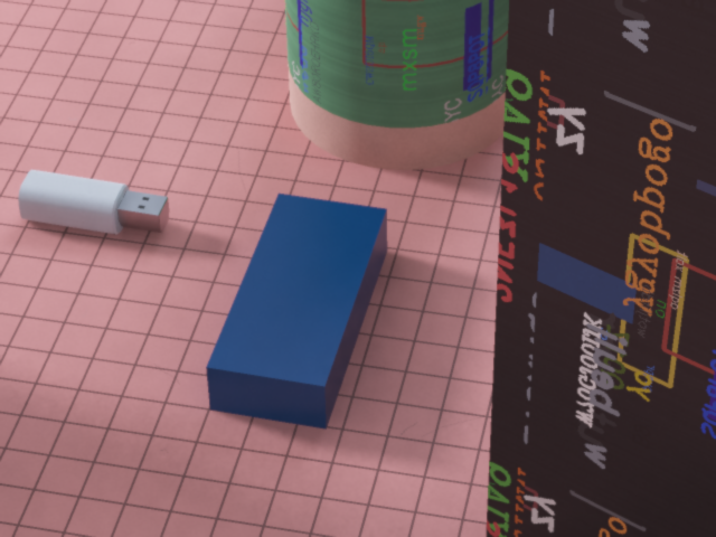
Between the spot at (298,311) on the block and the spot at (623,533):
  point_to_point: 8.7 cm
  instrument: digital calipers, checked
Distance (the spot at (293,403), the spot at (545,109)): 11 cm
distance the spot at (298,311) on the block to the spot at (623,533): 8.7 cm
